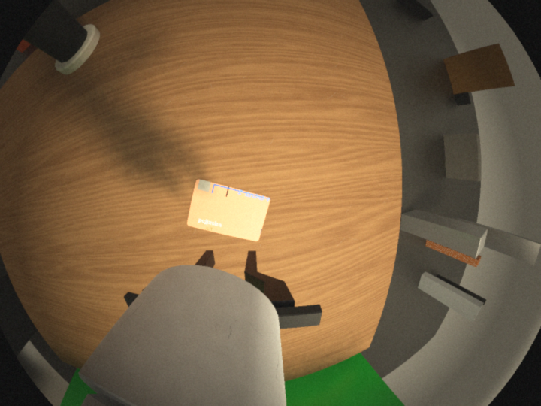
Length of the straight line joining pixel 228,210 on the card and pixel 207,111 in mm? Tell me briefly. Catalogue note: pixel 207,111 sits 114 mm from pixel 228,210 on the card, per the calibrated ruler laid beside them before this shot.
That's given as 114 mm.
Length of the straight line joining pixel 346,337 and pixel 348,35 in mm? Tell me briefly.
I get 575 mm.
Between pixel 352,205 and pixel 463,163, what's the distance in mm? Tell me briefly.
It comes to 2121 mm.
